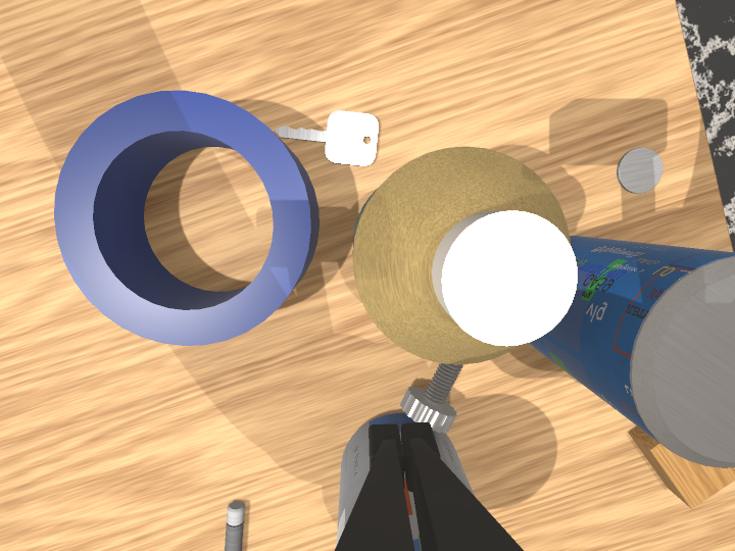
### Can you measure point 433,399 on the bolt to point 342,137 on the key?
5.7 inches

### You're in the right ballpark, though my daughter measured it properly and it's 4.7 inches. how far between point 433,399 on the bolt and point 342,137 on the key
4.7 inches

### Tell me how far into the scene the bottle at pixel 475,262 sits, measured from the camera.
3.3 inches

